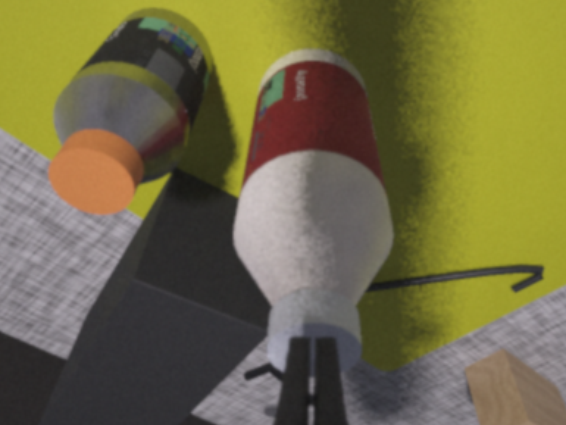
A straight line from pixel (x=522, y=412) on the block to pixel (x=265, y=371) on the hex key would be 22 cm long.
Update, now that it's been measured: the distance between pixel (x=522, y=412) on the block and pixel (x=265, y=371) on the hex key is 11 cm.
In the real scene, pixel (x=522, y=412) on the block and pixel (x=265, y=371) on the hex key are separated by 11 cm, point to point.
